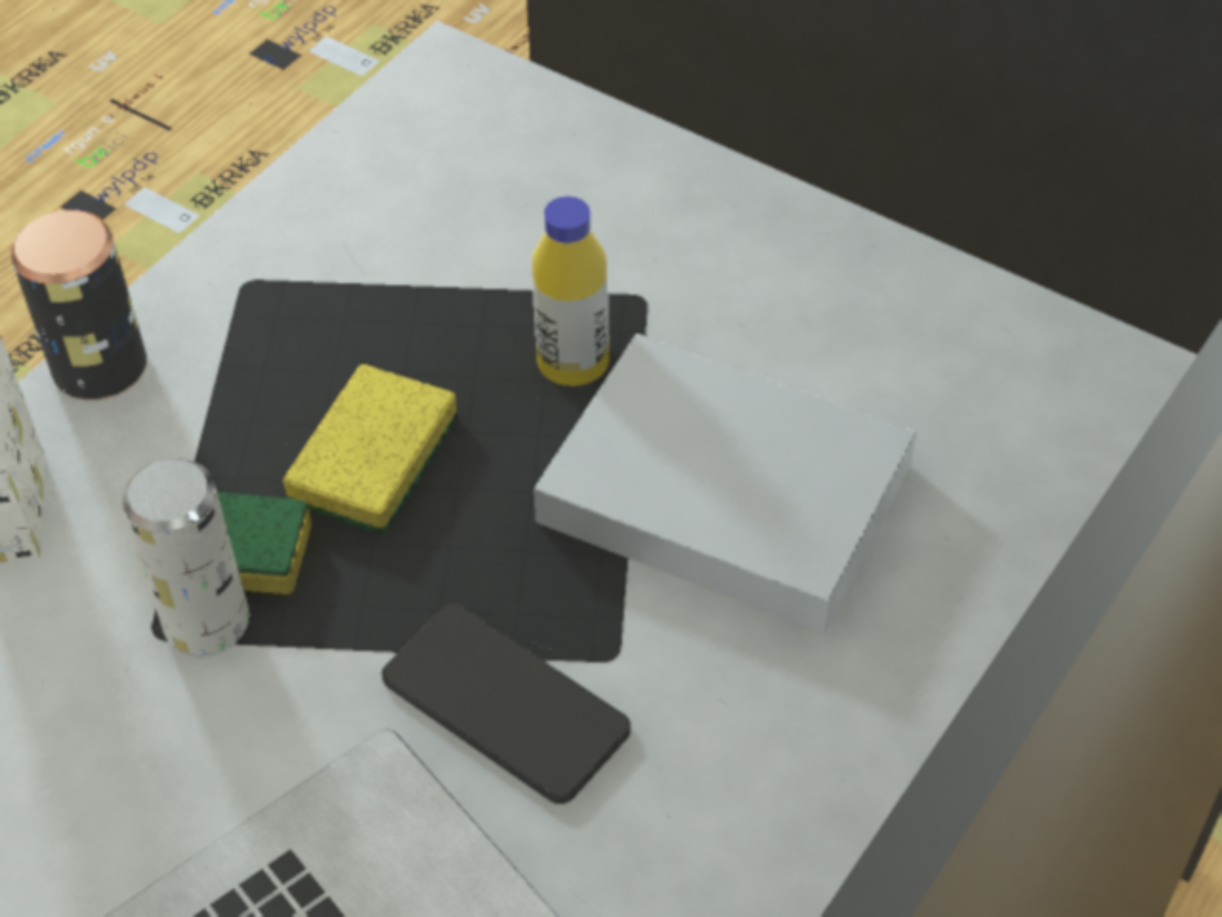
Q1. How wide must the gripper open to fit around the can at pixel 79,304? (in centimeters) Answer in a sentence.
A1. That'd be about 6.4 cm.

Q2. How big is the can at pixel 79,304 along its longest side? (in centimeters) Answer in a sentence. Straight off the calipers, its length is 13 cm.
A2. It's 13 cm long.

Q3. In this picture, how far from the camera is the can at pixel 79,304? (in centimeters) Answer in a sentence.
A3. The depth is 127.6 cm.

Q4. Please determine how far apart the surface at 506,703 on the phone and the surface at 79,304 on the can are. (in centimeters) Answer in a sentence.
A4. I get 38.4 cm.

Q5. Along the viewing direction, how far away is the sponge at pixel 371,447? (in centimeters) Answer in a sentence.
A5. The camera is 128.7 cm from the sponge at pixel 371,447.

